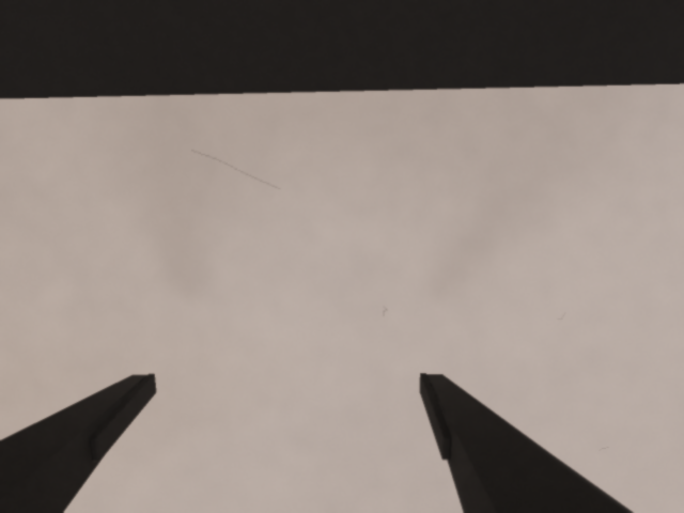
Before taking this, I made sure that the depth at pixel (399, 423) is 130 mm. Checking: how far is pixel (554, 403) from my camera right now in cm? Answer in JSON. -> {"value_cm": 12.8}
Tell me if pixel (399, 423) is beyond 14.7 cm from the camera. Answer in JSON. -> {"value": false}
